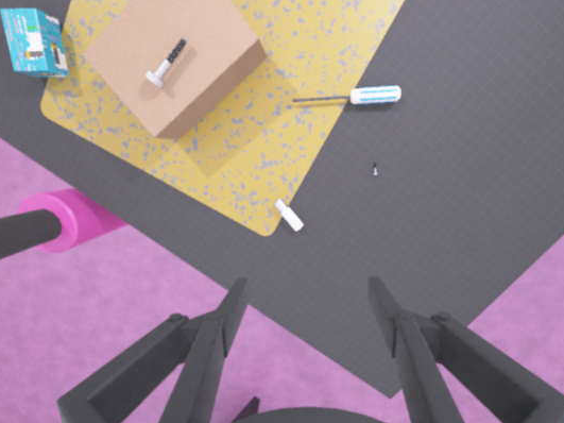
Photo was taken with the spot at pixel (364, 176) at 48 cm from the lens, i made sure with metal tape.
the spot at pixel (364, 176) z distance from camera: 48 cm
